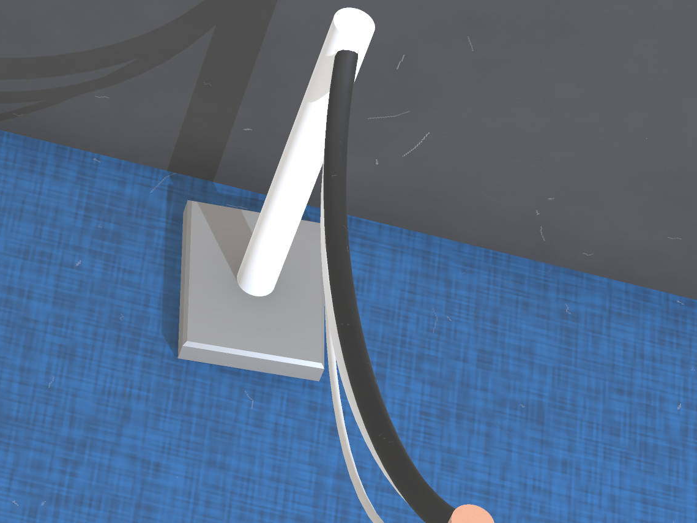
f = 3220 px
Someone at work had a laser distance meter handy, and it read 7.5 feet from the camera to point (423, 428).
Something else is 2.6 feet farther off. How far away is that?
10.1 feet
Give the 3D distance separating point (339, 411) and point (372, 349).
1.2 feet
